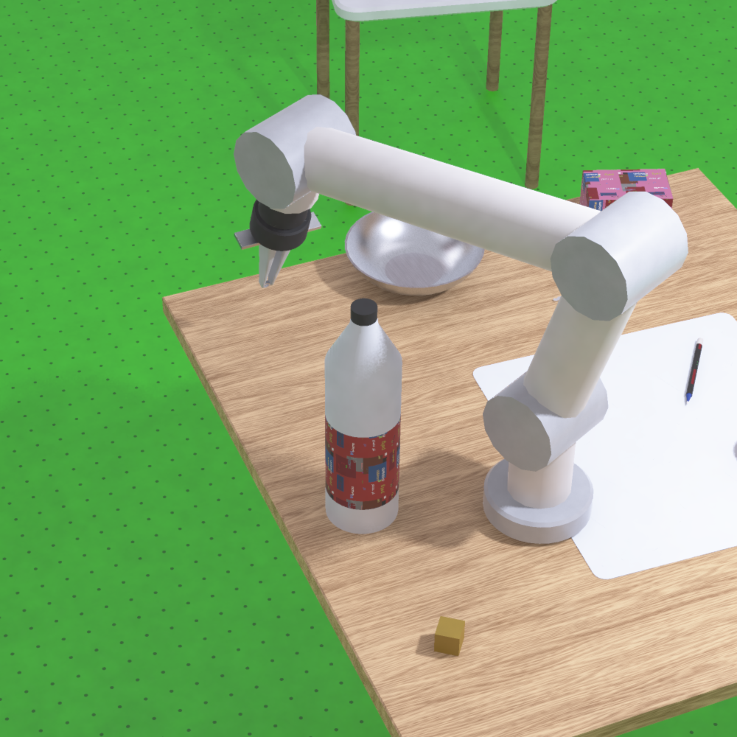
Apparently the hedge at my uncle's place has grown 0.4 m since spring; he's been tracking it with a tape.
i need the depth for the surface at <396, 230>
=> 2.8 m
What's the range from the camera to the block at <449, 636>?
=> 2.2 m
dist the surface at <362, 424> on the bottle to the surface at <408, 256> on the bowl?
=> 0.6 m
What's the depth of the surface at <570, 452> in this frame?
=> 2.3 m
